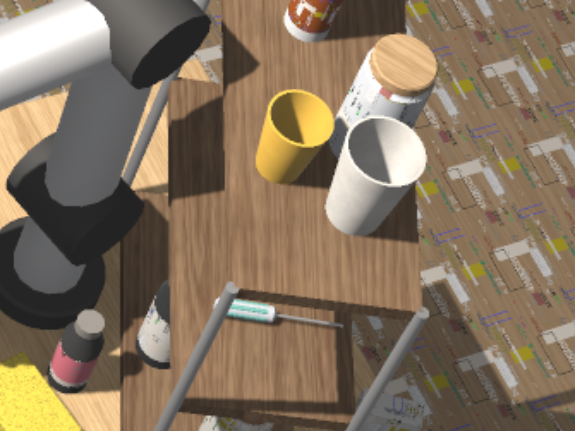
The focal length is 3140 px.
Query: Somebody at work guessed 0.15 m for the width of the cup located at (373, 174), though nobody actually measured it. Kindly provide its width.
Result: 0.07 m
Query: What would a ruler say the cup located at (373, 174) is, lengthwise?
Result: 0.12 m
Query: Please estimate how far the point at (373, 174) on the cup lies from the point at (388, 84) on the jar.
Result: 0.12 m
